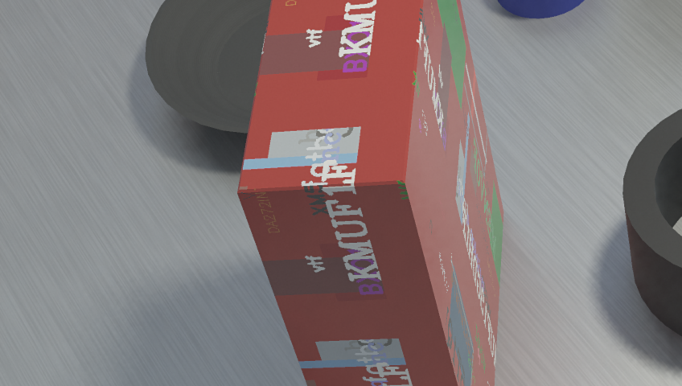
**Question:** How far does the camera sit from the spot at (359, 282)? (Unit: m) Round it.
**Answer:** 0.64

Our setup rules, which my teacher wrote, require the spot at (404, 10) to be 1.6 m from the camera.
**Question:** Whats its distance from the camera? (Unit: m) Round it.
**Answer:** 0.65

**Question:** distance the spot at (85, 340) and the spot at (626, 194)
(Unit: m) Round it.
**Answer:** 0.25

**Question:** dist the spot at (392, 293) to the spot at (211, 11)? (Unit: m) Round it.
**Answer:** 0.34

